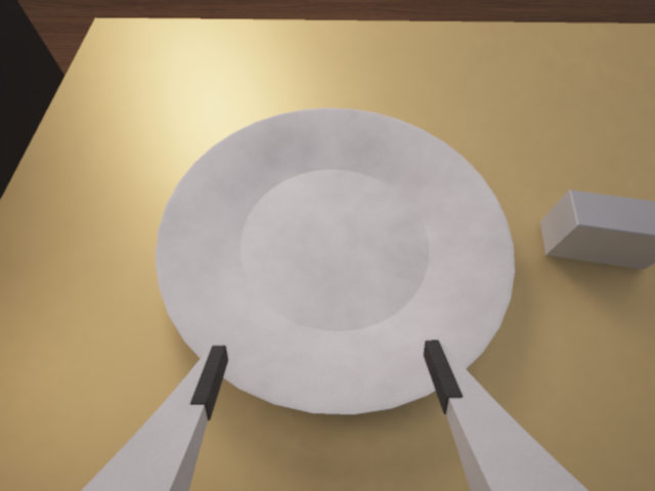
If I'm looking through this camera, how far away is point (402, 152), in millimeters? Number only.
293
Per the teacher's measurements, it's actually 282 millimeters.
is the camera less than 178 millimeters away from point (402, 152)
no
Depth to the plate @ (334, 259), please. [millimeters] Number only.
244
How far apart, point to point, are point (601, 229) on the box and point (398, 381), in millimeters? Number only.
153
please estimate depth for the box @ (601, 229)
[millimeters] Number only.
223
